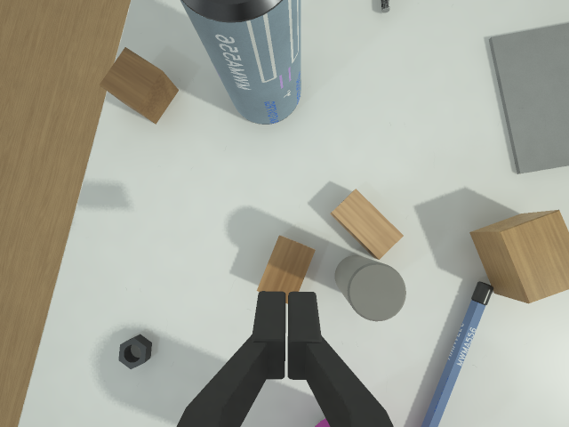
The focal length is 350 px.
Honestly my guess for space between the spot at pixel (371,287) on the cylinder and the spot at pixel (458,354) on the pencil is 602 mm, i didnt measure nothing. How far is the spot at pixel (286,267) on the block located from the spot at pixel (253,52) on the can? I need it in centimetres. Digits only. 13.6
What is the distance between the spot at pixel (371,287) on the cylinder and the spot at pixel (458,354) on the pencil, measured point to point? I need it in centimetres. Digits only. 10.9
